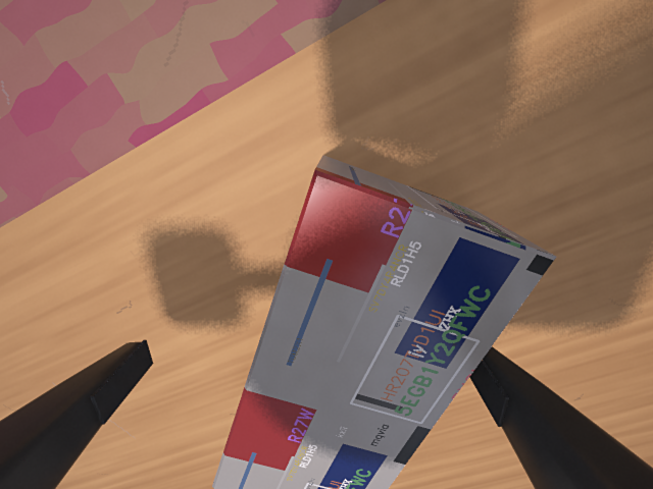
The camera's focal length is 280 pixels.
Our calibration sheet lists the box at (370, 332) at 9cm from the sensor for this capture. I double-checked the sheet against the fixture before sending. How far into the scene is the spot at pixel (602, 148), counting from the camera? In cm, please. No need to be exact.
It's 11cm away.
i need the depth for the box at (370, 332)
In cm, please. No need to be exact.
The depth is 9cm.
